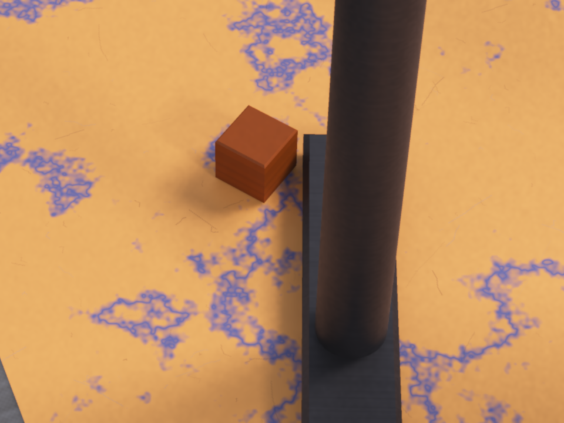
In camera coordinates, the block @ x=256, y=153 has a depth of 58.5 cm.
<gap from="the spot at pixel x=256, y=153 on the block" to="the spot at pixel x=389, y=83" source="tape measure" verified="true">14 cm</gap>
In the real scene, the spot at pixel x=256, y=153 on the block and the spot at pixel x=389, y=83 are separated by 14 cm, point to point.
